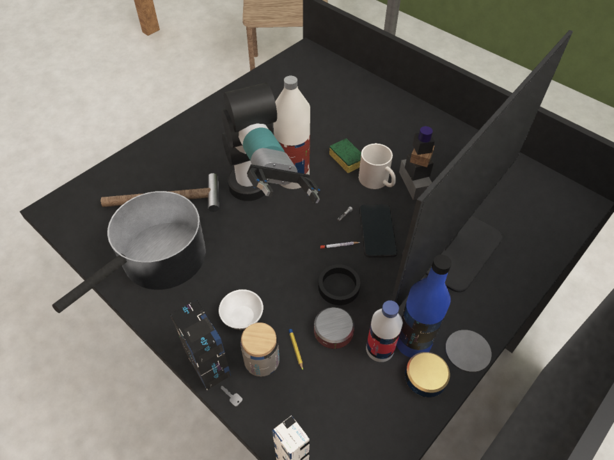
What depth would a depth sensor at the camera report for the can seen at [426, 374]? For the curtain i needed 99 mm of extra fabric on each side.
1056 mm

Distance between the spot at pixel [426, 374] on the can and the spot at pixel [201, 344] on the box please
445 mm

